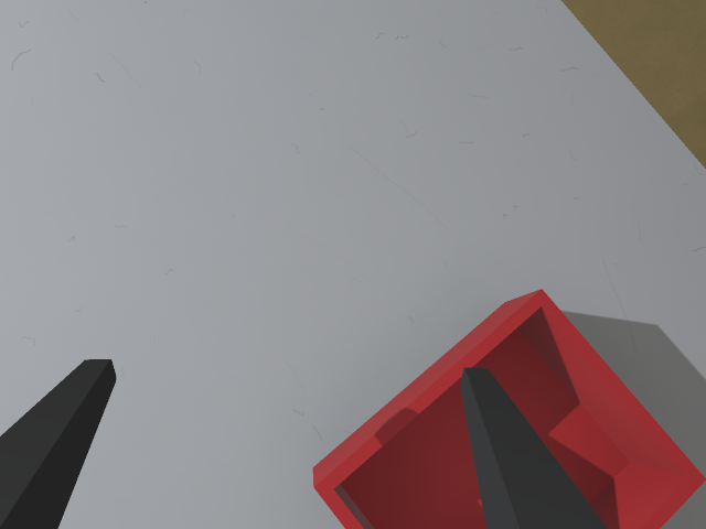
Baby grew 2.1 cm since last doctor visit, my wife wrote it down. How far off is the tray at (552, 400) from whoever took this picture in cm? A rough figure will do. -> 21 cm
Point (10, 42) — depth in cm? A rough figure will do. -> 23 cm
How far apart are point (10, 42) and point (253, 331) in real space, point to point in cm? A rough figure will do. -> 16 cm
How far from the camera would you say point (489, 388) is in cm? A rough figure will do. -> 12 cm
